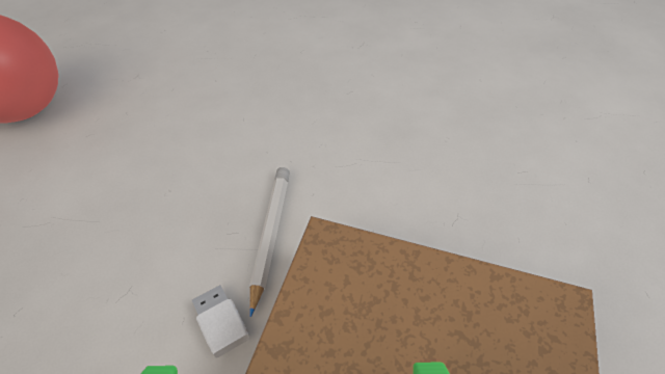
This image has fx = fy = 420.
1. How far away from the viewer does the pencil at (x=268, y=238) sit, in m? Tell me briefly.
Estimated at 0.21 m.
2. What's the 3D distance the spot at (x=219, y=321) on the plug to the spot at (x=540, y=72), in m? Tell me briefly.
approx 0.278 m
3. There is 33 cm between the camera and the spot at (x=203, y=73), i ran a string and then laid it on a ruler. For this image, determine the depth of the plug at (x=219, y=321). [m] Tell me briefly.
That's 0.198 m.
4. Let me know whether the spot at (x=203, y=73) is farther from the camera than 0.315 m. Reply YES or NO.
YES.
